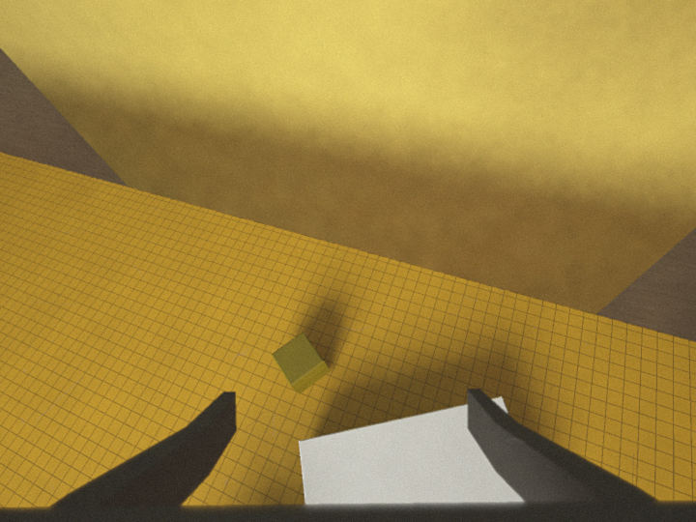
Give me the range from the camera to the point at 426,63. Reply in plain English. I'd say 21.5 inches.
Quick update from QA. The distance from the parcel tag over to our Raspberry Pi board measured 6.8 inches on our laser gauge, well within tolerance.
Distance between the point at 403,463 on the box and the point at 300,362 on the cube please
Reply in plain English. Around 4.1 inches.
